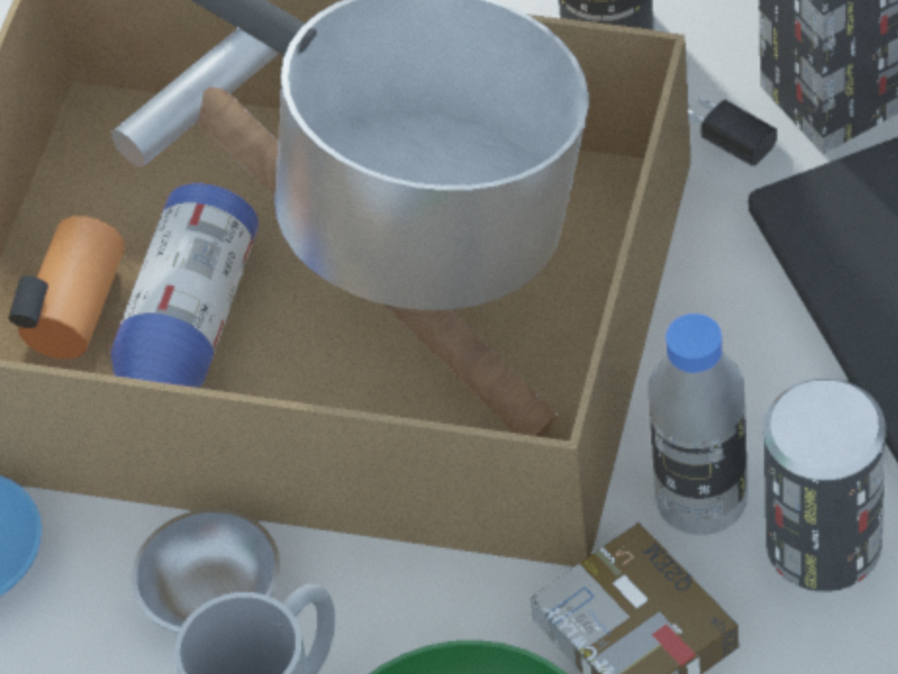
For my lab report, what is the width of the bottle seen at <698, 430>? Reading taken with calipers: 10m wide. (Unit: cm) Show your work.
10m can't be right, so I'll go by the picture.
Distance ~ 185.8 cm
Opposite edges: (652, 427), (745, 421)
Size in the image = sqrt((745 - 652)**2 + (427 - 421)**2) = 93 px
Focal length ~ 3390 px
Real size = distance * size in the image / focal length = 185.8 * 93 / 3390 = 5.1 cm
